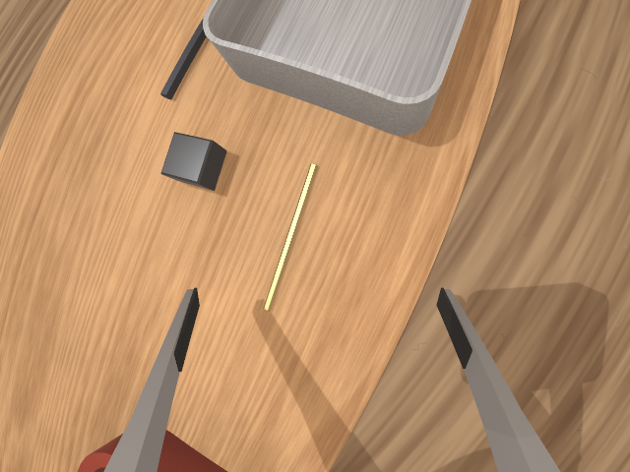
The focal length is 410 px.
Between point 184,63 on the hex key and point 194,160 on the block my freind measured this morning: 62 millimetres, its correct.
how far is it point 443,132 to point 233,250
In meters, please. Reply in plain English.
A string stretched from point 443,132 to point 233,250 would measure 0.113 m.
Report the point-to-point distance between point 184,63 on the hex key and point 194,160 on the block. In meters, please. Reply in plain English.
The Euclidean distance from point 184,63 on the hex key to point 194,160 on the block measures 0.062 m.
